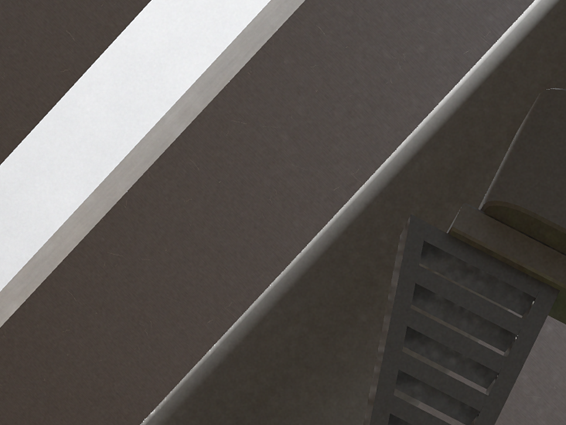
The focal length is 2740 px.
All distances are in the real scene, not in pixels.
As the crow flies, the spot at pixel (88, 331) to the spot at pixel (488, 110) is 231 centimetres.
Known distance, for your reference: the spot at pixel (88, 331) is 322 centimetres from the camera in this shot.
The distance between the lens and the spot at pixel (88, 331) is 322 centimetres.
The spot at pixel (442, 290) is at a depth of 50 centimetres.
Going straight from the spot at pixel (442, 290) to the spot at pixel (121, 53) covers 143 centimetres.
